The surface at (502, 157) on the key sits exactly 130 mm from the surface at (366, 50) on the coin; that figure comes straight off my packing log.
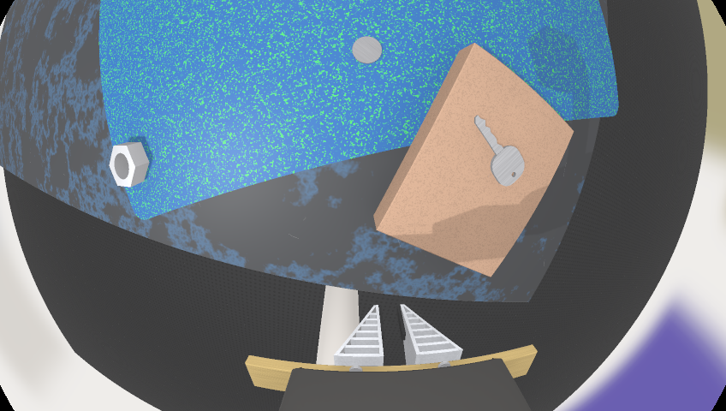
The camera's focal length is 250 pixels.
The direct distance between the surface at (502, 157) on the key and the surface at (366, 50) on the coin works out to 130 mm.
